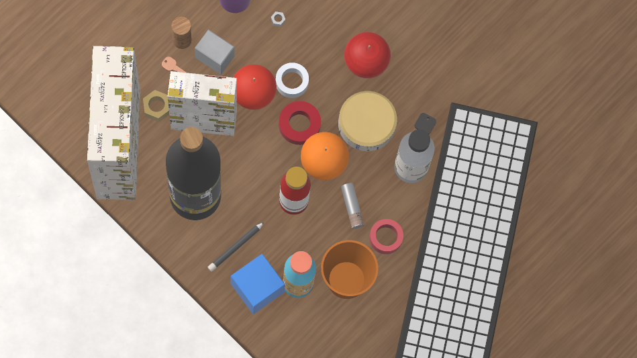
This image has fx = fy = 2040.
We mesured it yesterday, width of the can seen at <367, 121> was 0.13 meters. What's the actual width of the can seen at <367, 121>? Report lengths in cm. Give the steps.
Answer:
Real size = 13.0 cm, as given
There's nothing to calculate: the width is 13.0 cm.
